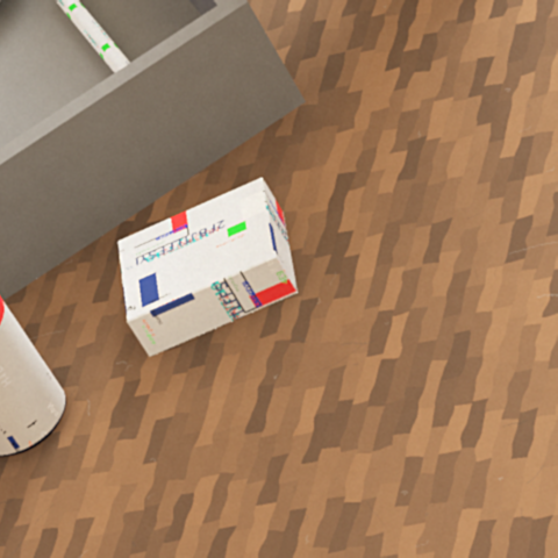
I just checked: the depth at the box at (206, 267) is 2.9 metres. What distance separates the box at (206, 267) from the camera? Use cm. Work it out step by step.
Distance from the camera ~ 290.0 cm (your figure)
There's nothing to calculate: the depth is 290.0 cm.
